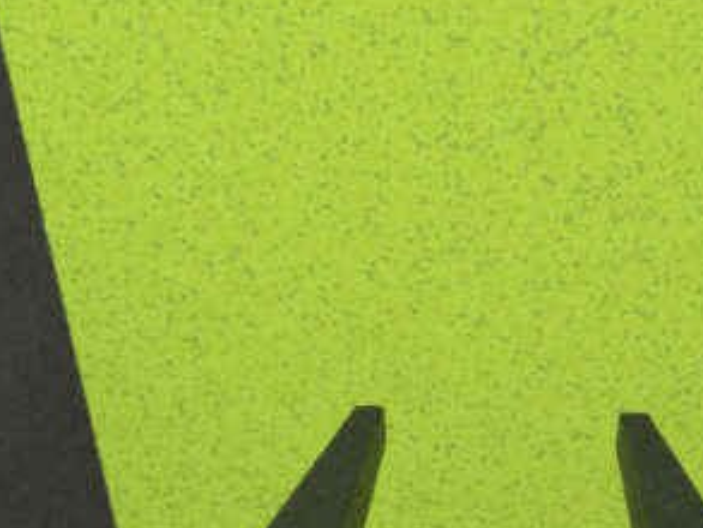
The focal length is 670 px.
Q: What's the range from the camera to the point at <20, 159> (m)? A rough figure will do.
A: roughly 0.69 m
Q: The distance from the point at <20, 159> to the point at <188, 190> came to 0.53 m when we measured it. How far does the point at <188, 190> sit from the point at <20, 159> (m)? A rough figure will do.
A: 0.53 m
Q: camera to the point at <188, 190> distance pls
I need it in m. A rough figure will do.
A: roughly 0.23 m
